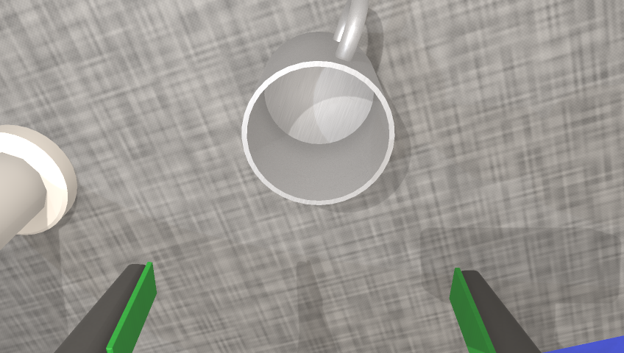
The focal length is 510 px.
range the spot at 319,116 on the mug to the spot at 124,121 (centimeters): 15.1
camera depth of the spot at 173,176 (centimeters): 41.3
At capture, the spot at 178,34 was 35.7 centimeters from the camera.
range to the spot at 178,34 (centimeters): 35.7
